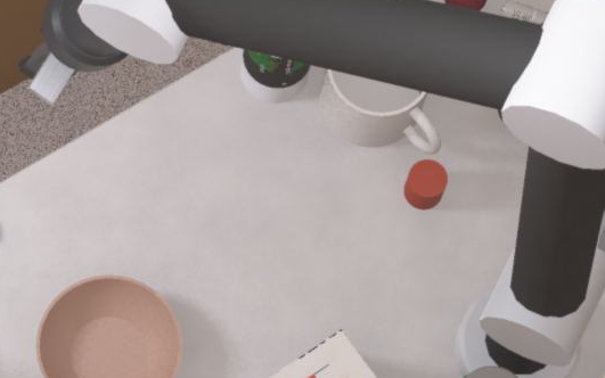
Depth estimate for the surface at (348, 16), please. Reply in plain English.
The camera sees the surface at (348, 16) at a depth of 1.97 m.
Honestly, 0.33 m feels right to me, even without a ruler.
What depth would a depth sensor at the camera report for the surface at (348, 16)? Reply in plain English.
Relative to the camera, the surface at (348, 16) sits at a depth of 1.97 m.
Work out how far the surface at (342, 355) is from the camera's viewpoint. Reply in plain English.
Along the camera's viewing axis, the surface at (342, 355) is 2.41 m out.
